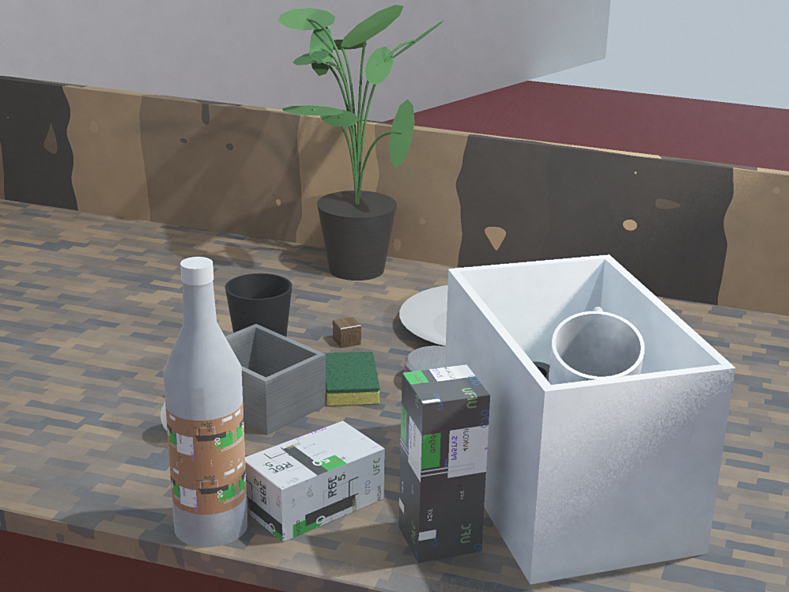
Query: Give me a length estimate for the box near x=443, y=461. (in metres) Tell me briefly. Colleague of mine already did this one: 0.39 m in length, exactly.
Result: The overall length of the box near x=443, y=461 works out to 0.39 m.
